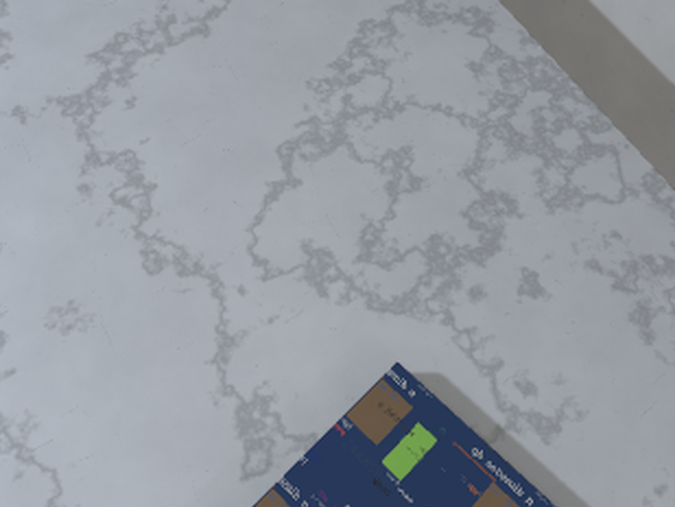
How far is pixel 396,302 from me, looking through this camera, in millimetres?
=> 456 millimetres
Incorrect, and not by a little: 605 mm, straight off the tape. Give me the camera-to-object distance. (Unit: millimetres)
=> 605 millimetres
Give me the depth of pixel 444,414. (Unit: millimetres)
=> 536 millimetres
